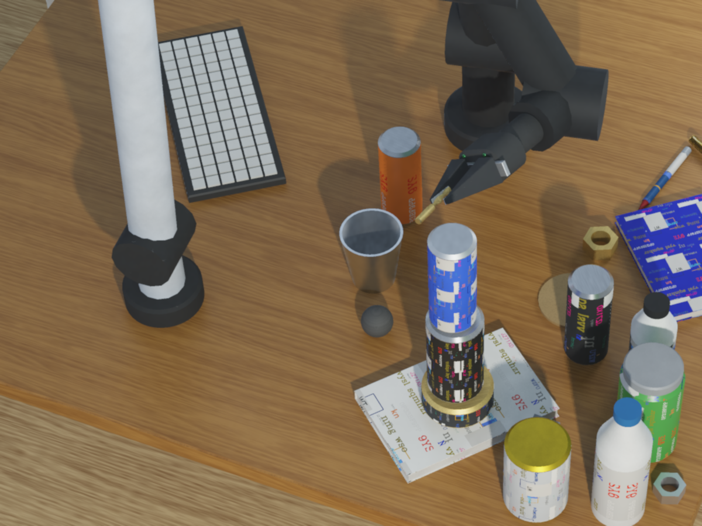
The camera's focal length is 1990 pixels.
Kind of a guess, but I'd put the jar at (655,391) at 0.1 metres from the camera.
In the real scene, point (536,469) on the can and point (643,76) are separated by 0.7 metres, point to point.
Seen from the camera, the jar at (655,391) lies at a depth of 2.2 metres.
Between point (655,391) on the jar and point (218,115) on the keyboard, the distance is 0.8 metres.
